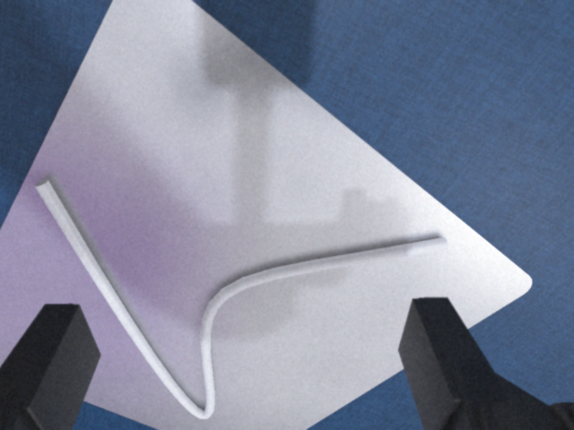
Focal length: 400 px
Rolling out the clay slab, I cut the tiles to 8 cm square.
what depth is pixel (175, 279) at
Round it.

23 cm.

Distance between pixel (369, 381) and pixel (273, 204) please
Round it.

16 cm.

